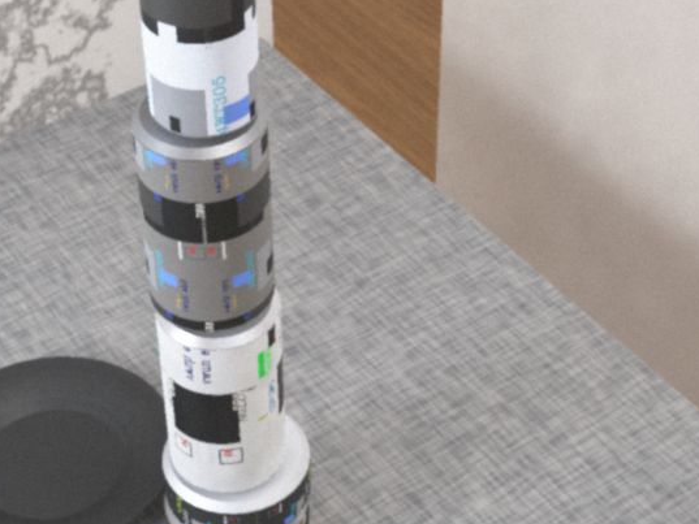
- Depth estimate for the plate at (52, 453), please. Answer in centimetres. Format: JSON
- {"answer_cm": 108.5}
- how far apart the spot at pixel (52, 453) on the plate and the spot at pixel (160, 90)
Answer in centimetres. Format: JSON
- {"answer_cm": 35.8}
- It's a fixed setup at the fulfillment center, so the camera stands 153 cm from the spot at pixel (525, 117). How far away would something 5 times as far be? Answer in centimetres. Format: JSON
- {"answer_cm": 765}
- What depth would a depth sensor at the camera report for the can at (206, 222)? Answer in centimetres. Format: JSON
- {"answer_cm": 84.1}
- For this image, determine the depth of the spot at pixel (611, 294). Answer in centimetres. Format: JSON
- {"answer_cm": 153}
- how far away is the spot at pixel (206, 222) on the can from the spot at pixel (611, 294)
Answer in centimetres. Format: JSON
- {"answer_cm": 75.3}
